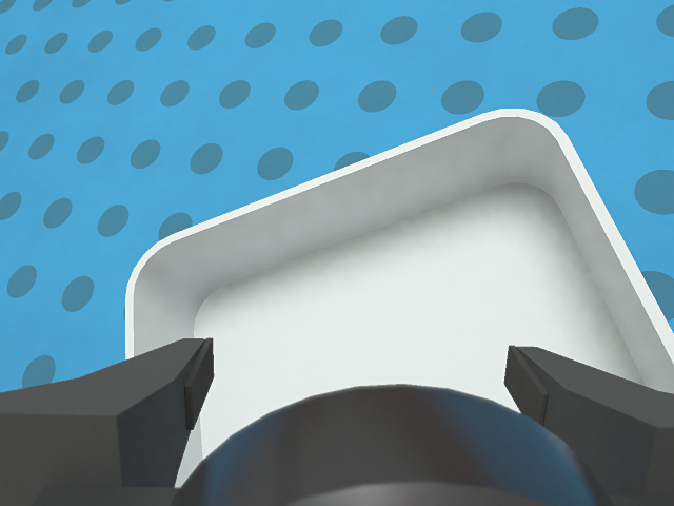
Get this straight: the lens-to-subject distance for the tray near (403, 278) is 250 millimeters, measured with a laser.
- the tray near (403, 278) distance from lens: 250 millimeters.
